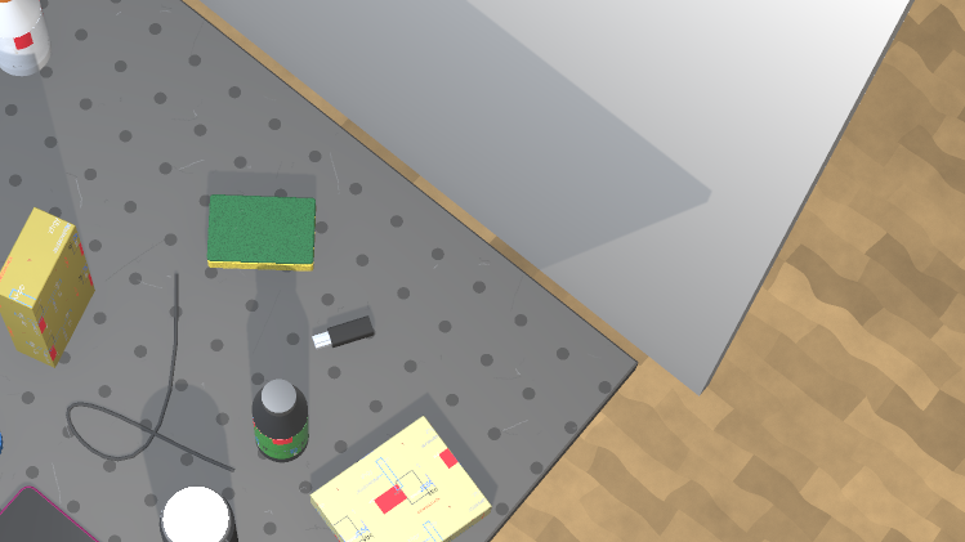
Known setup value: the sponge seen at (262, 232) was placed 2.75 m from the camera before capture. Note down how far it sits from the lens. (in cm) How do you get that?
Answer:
Distance from the camera = 275.0 cm (given)
No estimate is needed, so the answer is 275.0 cm.
